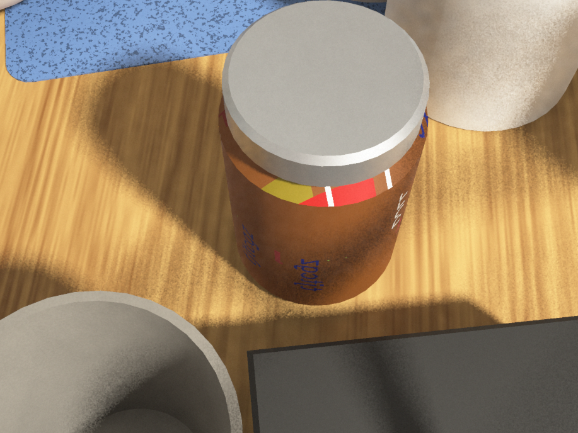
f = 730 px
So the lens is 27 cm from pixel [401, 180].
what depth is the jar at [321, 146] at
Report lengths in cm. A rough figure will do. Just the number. 25
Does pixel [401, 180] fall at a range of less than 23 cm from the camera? no
